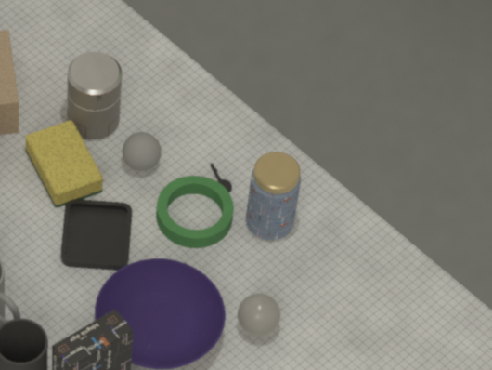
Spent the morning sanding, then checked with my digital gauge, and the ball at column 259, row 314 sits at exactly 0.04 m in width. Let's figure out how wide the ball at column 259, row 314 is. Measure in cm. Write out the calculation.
Physical span = 4.0 cm (from the question)
There's nothing to calculate: the width is 4.0 cm.
